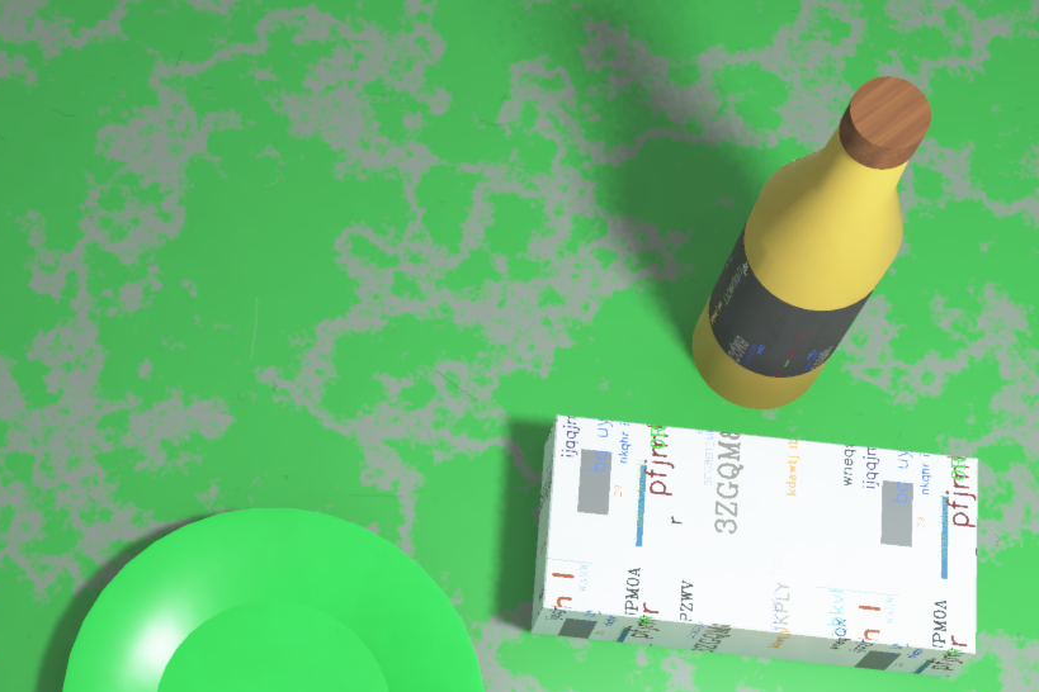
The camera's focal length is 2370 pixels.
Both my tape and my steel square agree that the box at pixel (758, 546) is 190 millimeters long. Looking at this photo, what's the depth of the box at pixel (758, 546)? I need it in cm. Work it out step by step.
True size = 19.0 cm (from the question)
Endpoints: (539, 523), (975, 569)
Apparent size = √((975 - 539)² + (569 - 523)²) = 438 px
Distance from the camera = focal length · true size / apparent size = 2370 · 19.0 / 438 = 102.8 cm
